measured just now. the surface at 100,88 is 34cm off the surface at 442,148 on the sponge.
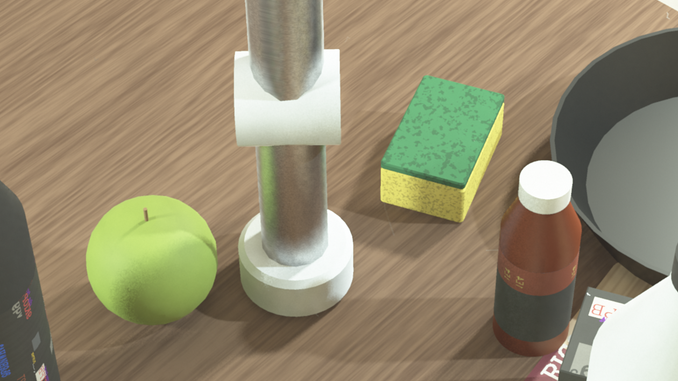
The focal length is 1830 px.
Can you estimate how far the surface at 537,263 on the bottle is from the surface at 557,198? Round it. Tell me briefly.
6cm
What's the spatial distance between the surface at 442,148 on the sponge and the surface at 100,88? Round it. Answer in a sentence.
It comes to 34cm.
